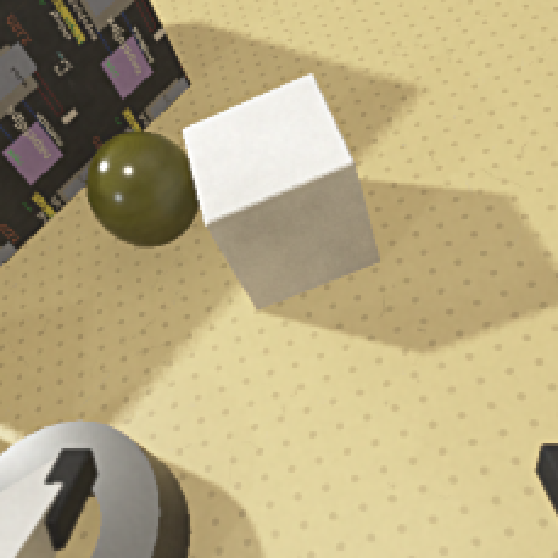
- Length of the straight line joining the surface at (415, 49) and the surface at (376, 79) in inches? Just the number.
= 0.8
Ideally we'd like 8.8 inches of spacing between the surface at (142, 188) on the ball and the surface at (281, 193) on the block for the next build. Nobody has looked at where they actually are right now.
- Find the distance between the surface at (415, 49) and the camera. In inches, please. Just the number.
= 10.1
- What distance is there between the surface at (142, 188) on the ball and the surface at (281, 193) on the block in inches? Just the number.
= 2.3
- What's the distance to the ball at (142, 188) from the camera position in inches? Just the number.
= 8.1
